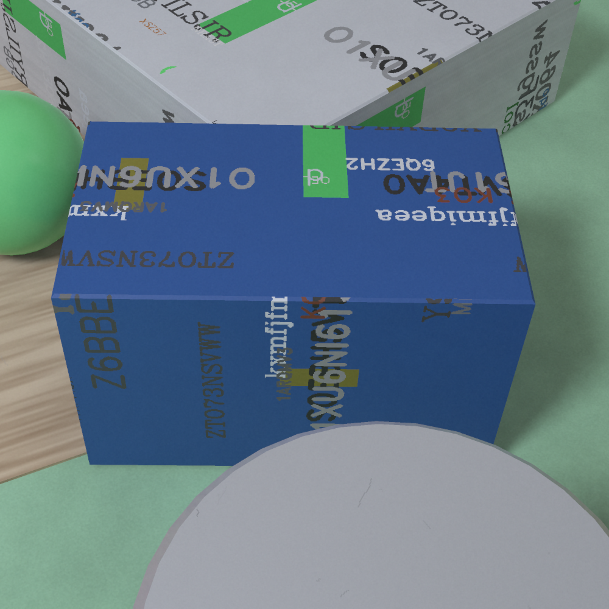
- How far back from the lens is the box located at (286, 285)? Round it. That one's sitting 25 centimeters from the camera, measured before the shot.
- 25 centimeters
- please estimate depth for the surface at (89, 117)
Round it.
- 39 centimeters
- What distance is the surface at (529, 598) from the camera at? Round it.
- 15 centimeters
